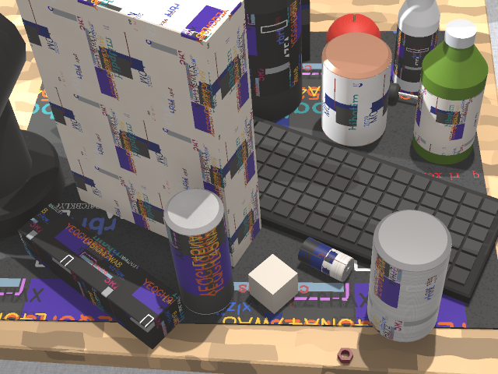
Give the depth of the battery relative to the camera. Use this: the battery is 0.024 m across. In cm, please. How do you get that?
True size = 2.4 cm (given)
Edge pixels: (320, 271), (331, 247)
Size in pixels = √((331 - 320)² + (271 - 247)²) = 26 px
Focal length ≈ 850 px
Distance = focal length × true size / size in pixels = 850 × 2.4 / 26 = 78.5 cm
